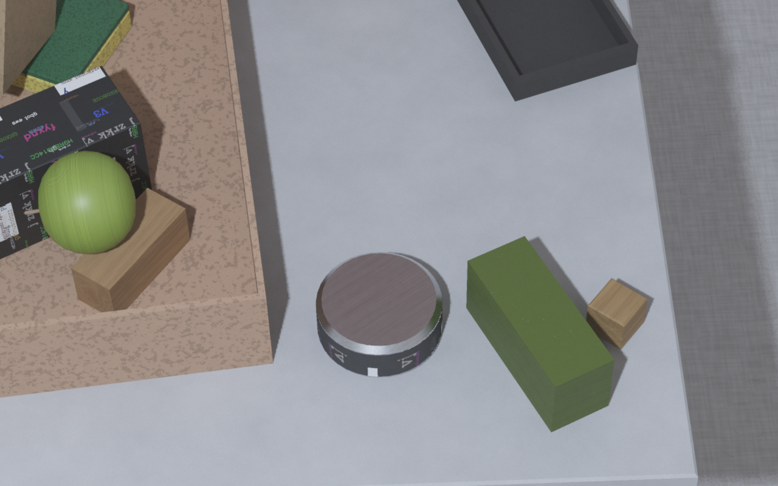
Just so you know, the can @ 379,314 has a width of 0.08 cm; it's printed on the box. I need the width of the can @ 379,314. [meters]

I think there's been a mix-up: it looks like 0.08 m, not 0.08 cm.

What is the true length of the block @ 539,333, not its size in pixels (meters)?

Probably 0.13 m.

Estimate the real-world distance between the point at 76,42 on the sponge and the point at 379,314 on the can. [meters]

roughly 0.34 m

